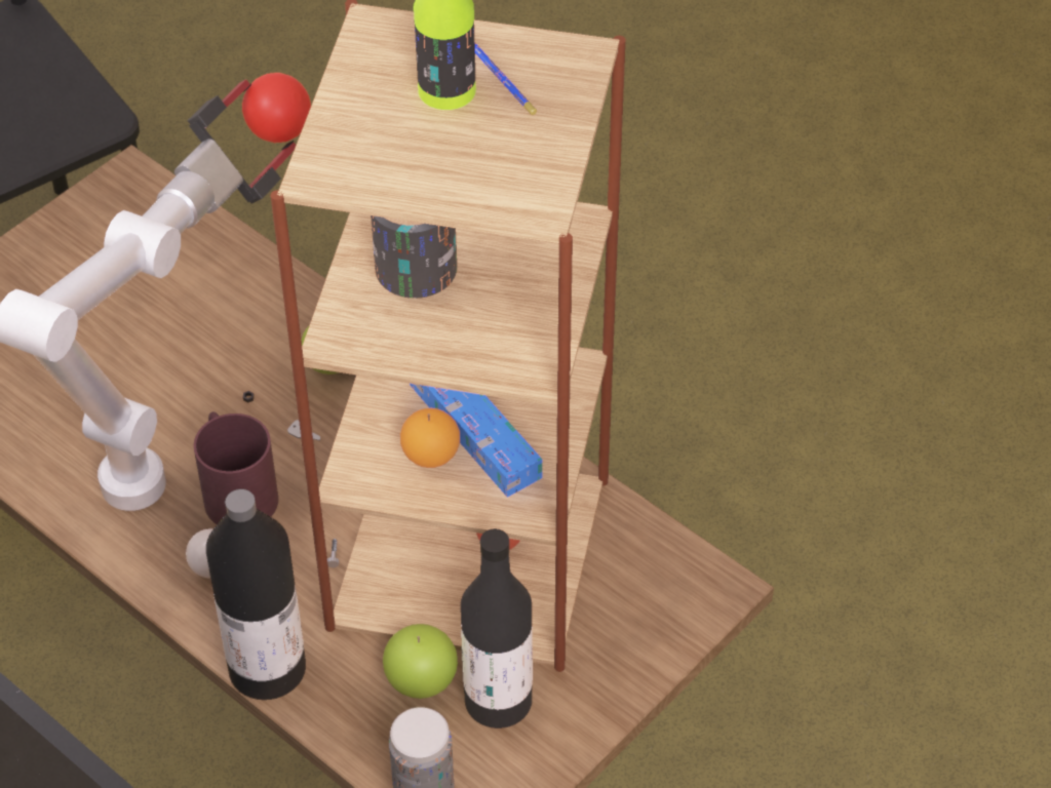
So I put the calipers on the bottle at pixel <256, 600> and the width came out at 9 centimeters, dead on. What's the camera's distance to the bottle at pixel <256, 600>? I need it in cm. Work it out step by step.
Actual span = 9.0 cm (as stated)
Edges: (215, 602), (294, 587)
Apparent span = sqrt((294 - 215)^2 + (602 - 587)^2) = 80 px
Focal length ≈ 2310 px
Distance = focal length * actual span / apparent span = 2310 * 9.0 / 80 = 259.9 cm
